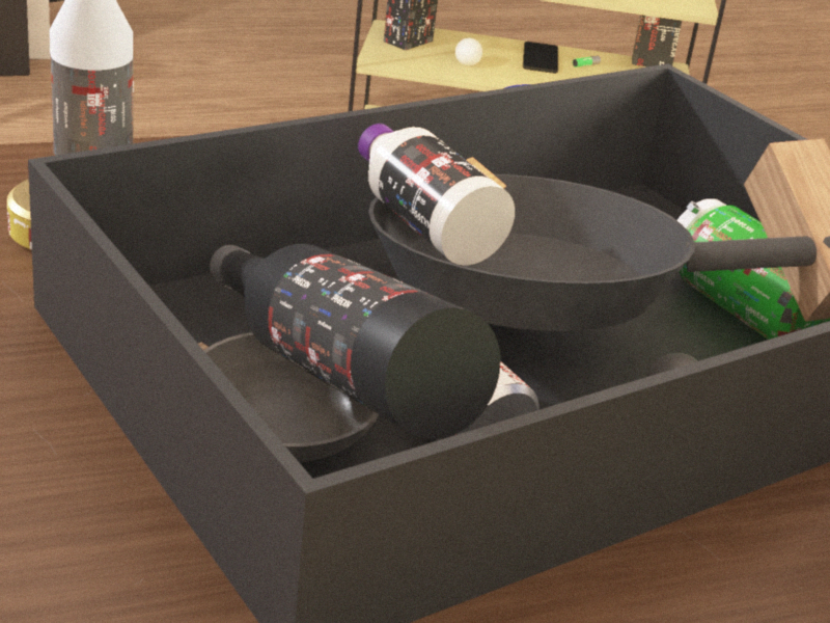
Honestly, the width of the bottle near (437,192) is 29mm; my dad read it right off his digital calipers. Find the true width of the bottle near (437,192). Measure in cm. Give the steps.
True span: about 2.9 cm (from the question)
So the width is 2.9 cm.
